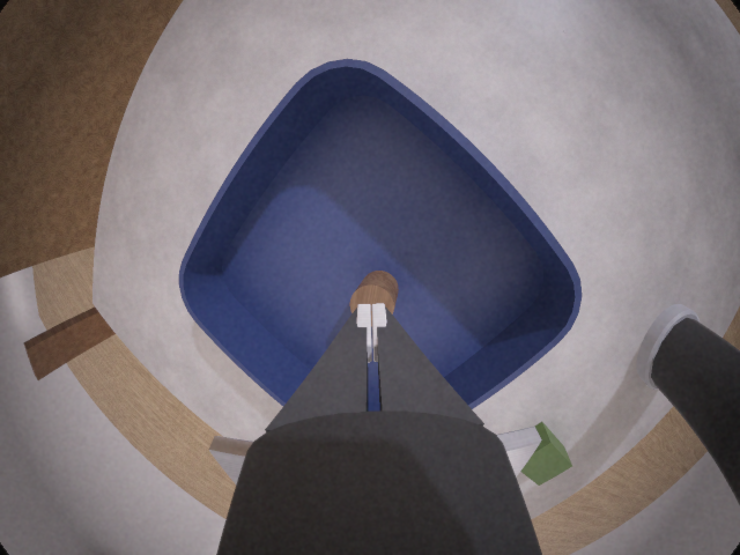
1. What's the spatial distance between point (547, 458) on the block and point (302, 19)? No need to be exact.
45 cm
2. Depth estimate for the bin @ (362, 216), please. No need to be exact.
19 cm
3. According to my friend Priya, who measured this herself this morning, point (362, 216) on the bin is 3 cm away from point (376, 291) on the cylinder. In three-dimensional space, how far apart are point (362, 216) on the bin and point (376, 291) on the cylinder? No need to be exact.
3 cm
